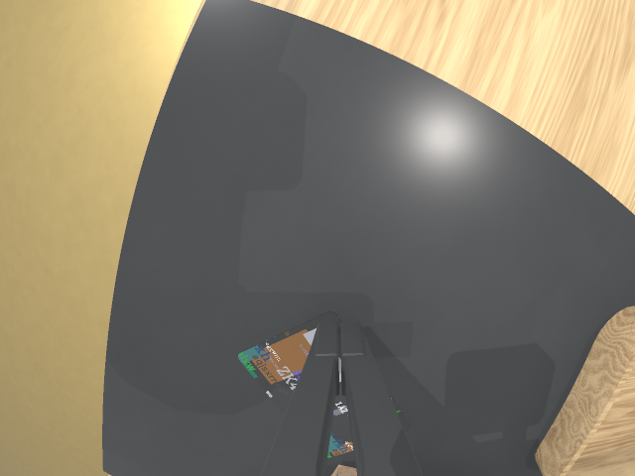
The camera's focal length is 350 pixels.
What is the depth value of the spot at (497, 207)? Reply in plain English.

Close to 132 millimeters.

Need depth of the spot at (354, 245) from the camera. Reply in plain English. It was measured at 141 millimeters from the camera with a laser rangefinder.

Using the given value, 141 millimeters.

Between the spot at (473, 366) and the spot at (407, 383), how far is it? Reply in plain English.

It comes to 34 millimeters.

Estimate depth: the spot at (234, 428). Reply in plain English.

The camera is 178 millimeters from the spot at (234, 428).

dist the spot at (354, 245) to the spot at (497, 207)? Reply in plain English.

I get 61 millimeters.

